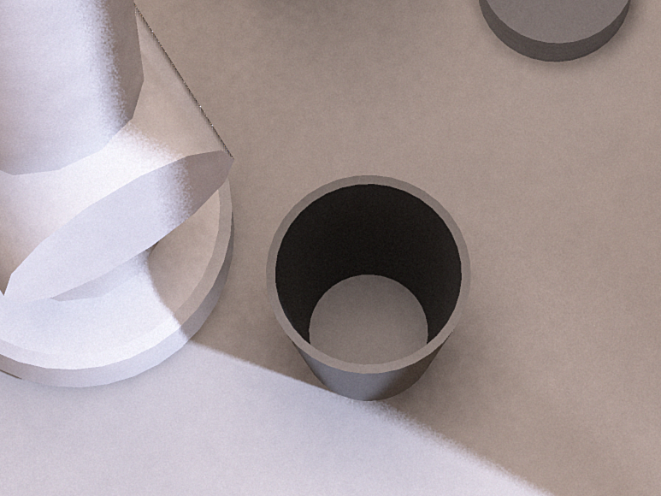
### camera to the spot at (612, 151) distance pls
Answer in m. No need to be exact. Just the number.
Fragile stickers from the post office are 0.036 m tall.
1.5

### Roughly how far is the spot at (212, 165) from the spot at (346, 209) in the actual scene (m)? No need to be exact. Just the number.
0.1

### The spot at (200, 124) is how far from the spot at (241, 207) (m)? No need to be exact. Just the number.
0.2

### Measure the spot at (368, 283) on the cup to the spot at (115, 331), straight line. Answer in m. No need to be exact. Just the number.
0.1

